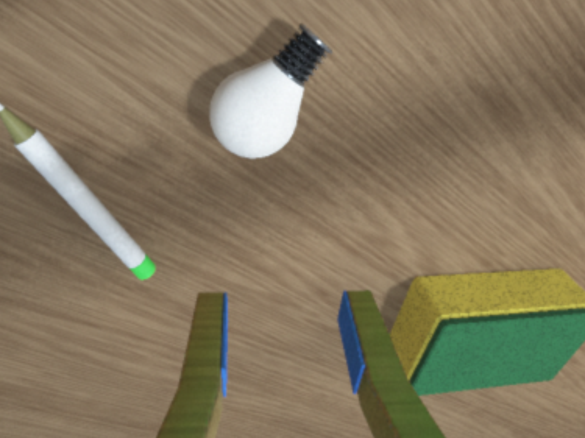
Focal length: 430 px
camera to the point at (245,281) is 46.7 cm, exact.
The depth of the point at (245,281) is 46.7 cm.
